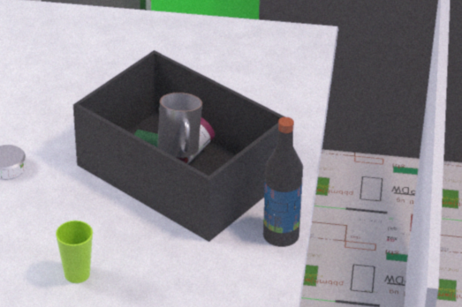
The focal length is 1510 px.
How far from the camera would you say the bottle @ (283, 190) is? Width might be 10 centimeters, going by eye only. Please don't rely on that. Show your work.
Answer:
Actual size ≈ 7.4 cm
Endpoints: (265, 181), (302, 182)
Size in the image = √((302 - 265)² + (182 - 181)²) = 37 px
Distance = focal length × actual size / size in the image = 1510 × 7.4 / 37 = 302.0 cm
